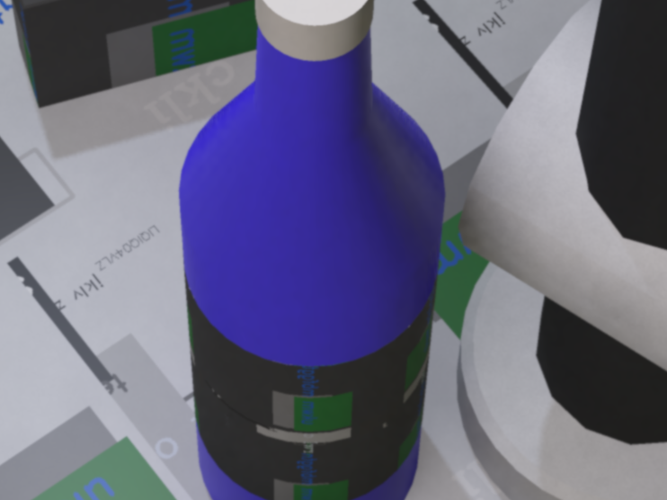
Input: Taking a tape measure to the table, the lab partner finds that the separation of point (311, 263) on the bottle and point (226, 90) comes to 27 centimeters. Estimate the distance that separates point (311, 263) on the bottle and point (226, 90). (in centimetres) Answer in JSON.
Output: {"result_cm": 27}
